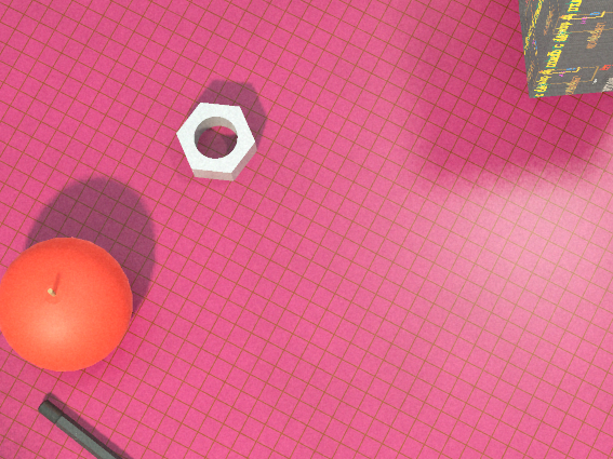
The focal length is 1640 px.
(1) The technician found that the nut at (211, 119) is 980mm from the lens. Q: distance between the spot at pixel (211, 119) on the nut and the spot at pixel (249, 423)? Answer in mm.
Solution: about 182mm
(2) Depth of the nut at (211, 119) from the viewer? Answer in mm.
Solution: 980mm
